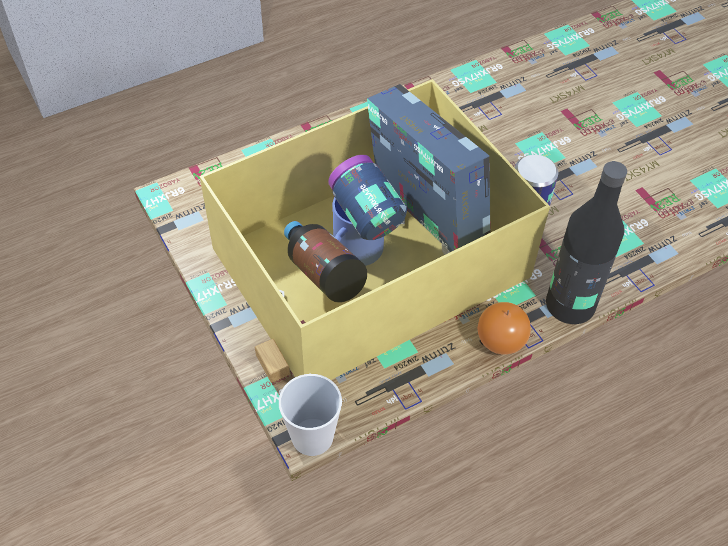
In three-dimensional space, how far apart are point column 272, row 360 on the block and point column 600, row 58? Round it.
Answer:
roughly 0.9 metres
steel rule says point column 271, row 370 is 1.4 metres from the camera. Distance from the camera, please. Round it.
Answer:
1.4 metres
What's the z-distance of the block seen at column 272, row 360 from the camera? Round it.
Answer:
roughly 1.4 metres
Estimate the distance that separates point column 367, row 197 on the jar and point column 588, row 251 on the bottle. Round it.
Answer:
roughly 0.3 metres
